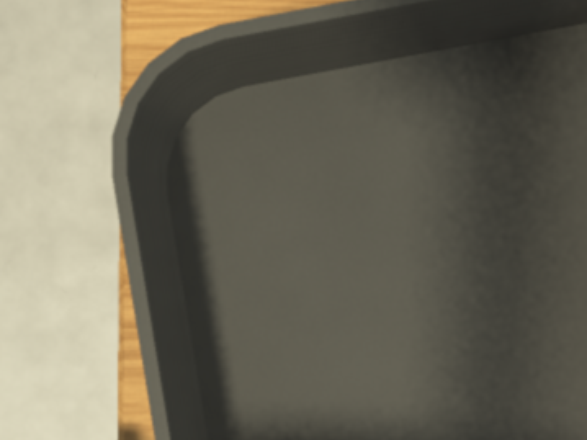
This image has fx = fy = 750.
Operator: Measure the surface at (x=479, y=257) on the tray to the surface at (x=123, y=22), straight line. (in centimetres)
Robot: 10.1 cm
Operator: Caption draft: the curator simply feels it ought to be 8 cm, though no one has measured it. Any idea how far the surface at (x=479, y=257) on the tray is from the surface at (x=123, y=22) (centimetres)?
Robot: 10.1 cm
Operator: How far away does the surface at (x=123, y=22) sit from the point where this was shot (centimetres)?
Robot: 18.2 cm
